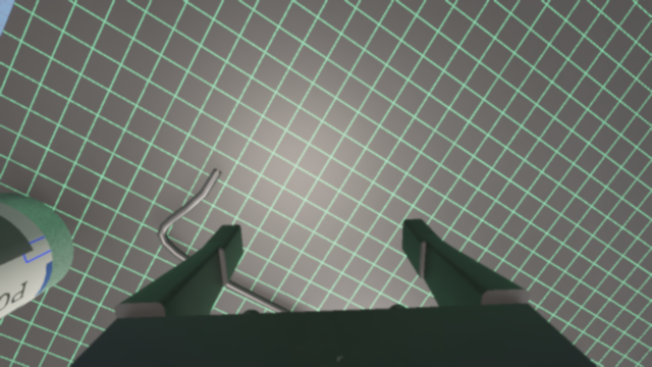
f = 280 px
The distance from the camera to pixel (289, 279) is 188 millimetres.
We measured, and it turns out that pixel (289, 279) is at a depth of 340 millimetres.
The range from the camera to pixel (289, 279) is 340 millimetres.
